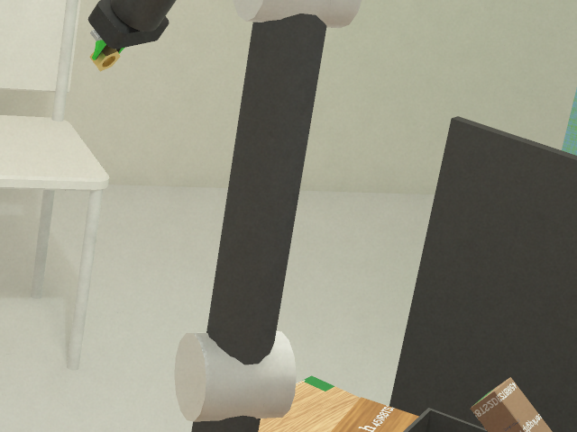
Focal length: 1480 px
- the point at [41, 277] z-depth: 3.62m
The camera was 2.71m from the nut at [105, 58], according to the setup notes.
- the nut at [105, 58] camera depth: 2.71m
